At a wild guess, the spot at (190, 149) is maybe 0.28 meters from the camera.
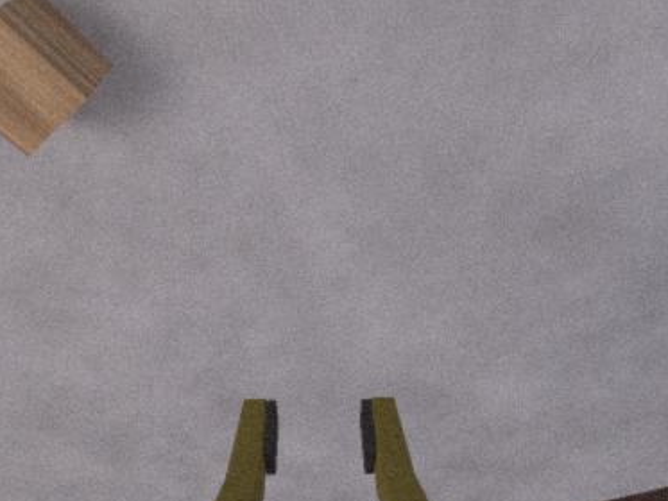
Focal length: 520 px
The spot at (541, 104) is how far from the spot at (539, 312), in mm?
That's roughly 121 millimetres.
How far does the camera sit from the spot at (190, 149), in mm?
213 millimetres from the camera.
